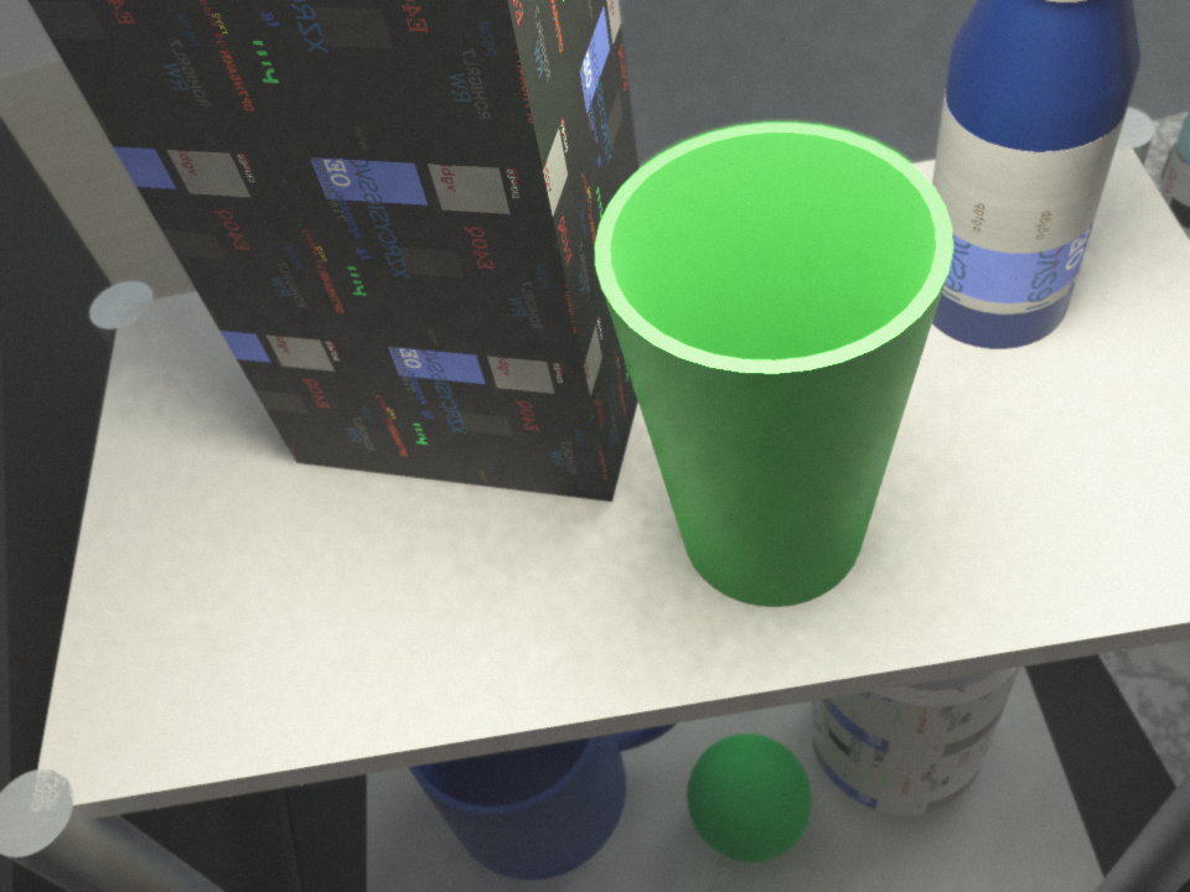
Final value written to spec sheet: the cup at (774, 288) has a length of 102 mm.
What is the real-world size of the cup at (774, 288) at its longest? 102 mm
